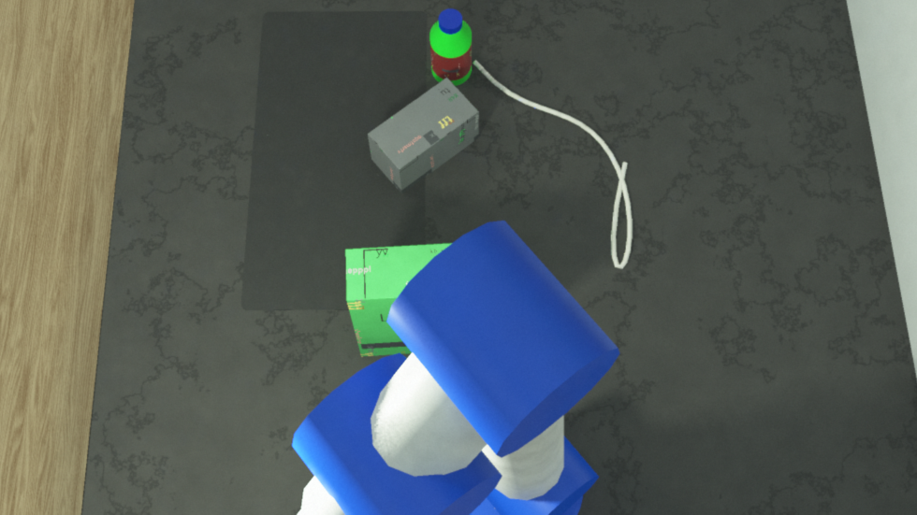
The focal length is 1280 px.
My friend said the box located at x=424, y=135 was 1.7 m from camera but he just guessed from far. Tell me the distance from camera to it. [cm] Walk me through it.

Physical size ≈ 14.0 cm
Endpoints: (379, 167), (469, 102)
Size in pixels = √((469 − 379)² + (167 − 102)²) = 111 px
Distance from the camera = focal length × physical size / size in pixels = 1280 × 14.0 / 111 = 161.4 cm
